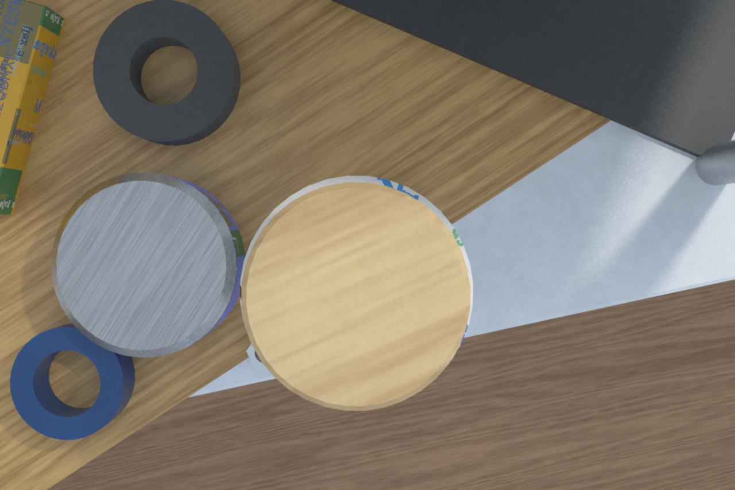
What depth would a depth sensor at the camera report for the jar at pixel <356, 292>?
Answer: Around 26.2 centimeters.
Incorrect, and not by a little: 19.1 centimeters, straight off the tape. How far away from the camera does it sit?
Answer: 19.1 centimeters.
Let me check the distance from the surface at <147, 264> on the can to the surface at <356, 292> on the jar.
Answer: Around 10 centimeters.
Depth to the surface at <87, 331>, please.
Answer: Around 26.3 centimeters.
